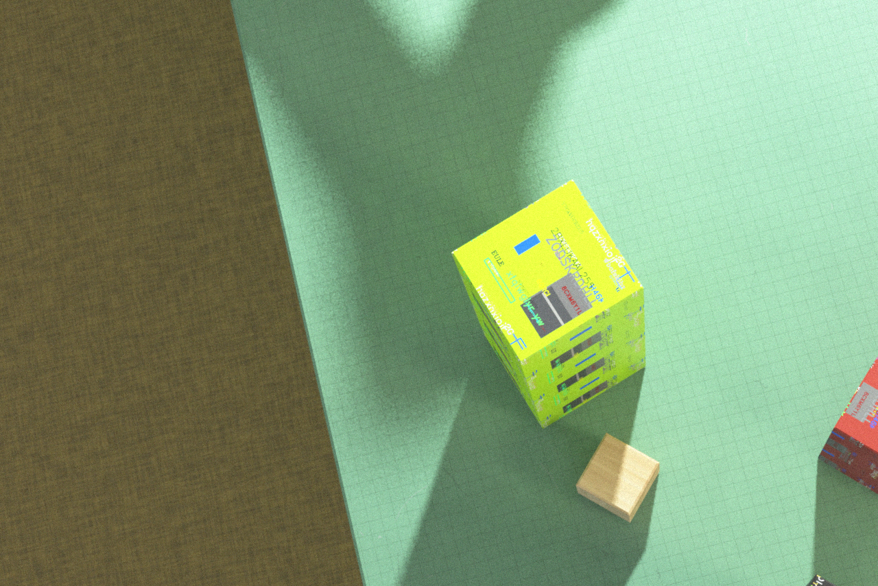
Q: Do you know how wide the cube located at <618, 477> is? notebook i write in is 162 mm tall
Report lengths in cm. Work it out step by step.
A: Distance from the camera ~ 108.8 cm
Opposite edges: (589, 461), (646, 493)
Size in pixels = sqrt((646 - 589)**2 + (493 - 461)**2) = 65 px
Focal length ~ 1870 px
Real size = distance from the camera * size in pixels / focal length = 108.8 * 65 / 1870 = 3.8 cm
